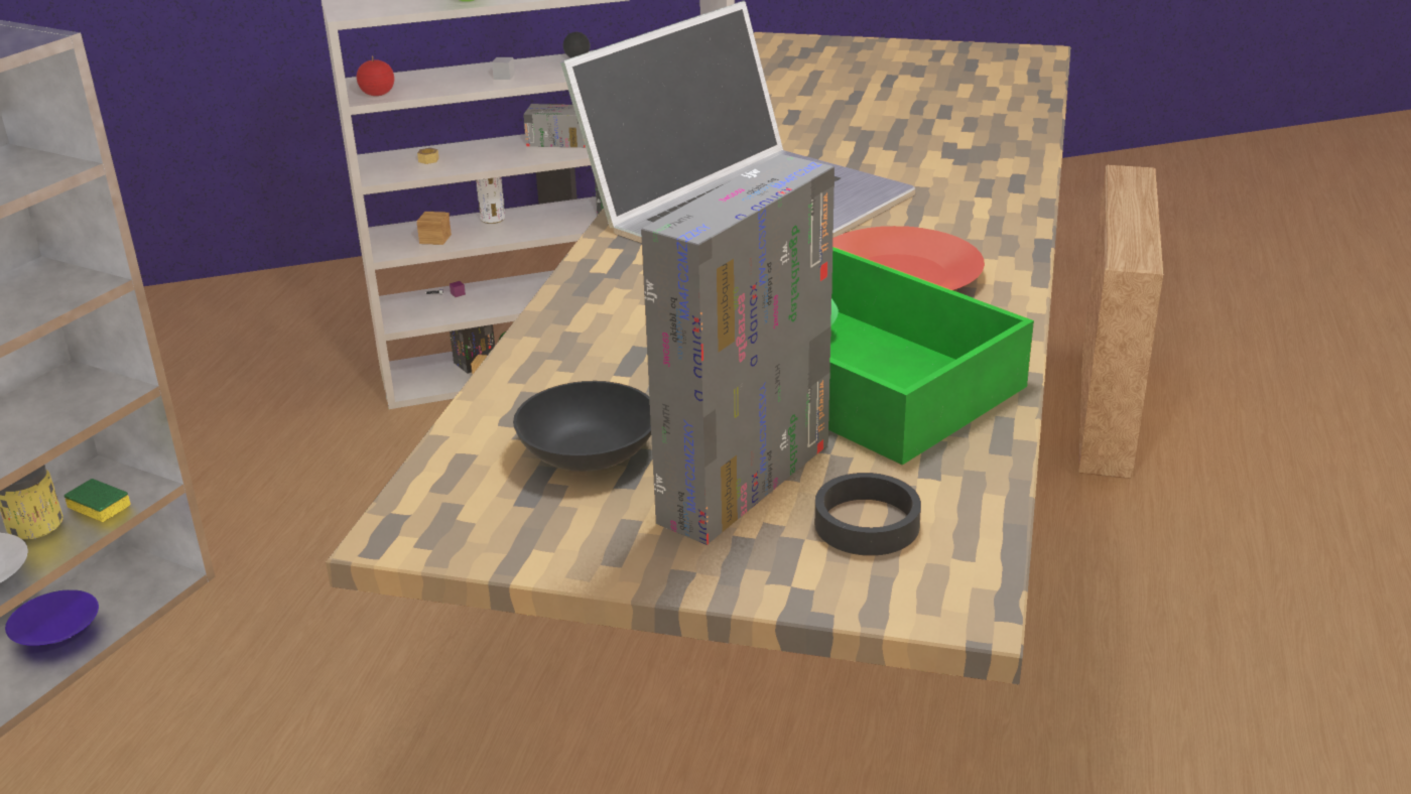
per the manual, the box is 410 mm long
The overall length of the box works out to 410 mm.
